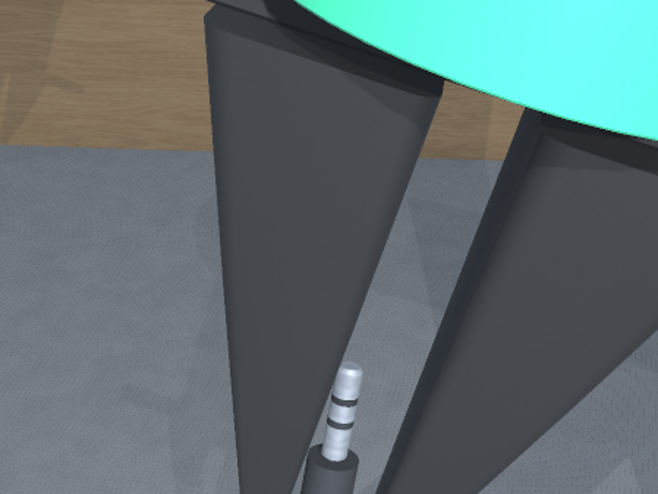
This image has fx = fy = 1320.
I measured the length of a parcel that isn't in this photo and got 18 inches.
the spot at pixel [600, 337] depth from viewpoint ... 6 inches
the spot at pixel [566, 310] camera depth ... 6 inches
